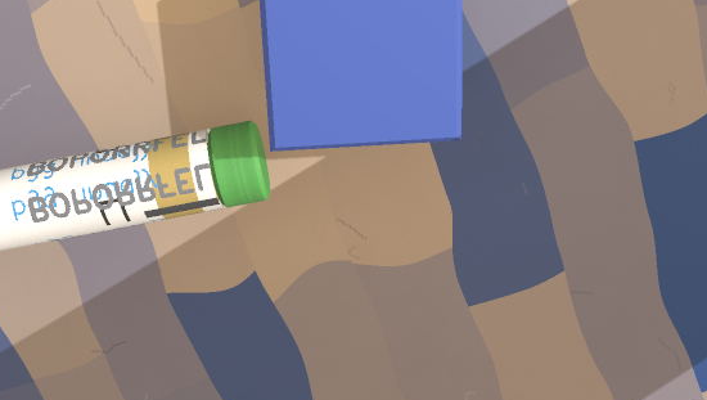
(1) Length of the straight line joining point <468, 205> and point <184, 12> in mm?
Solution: Roughly 81 mm.
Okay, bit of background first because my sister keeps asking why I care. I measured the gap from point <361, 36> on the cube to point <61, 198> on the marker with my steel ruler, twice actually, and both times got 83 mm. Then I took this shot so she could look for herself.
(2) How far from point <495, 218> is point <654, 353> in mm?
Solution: Roughly 62 mm.
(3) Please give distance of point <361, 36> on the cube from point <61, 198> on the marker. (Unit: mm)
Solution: 83 mm.
